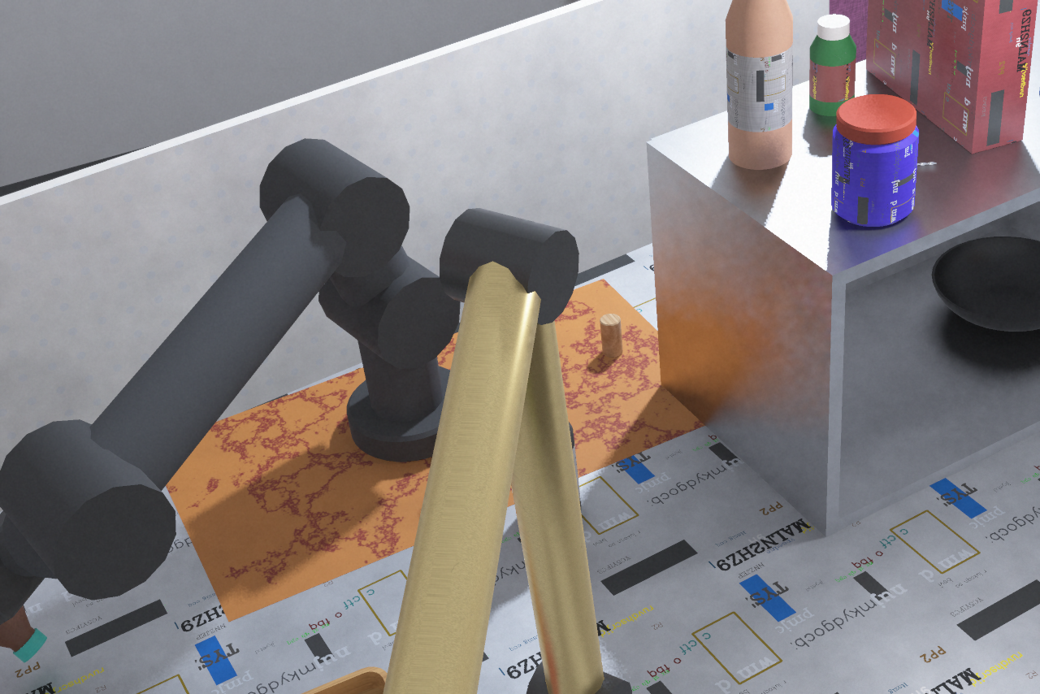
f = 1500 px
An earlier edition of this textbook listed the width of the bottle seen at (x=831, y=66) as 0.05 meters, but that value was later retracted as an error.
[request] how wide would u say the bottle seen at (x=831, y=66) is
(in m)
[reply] I'd put it at 0.04 meters.
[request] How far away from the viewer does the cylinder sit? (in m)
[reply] I'd say 1.68 meters.
